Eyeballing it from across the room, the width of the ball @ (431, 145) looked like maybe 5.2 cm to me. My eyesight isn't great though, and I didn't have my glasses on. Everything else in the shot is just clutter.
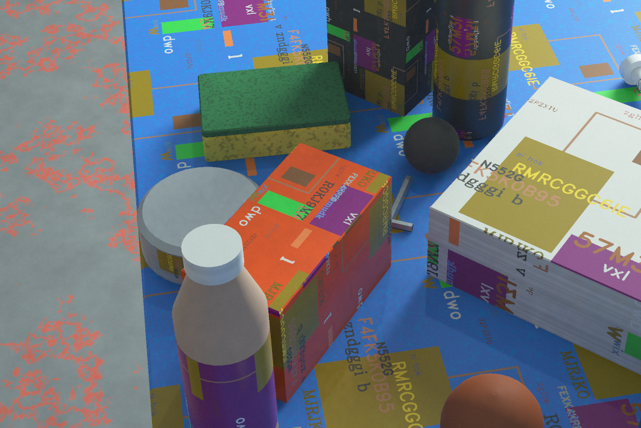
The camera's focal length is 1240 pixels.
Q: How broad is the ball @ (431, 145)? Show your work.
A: Depth ≈ 85.6 cm
Opposite edges: (403, 145), (459, 145)
Apparent size = 459 - 403 = 56 px
True size = depth * apparent size / focal length = 85.6 * 56 / 1240 = 3.9 cm
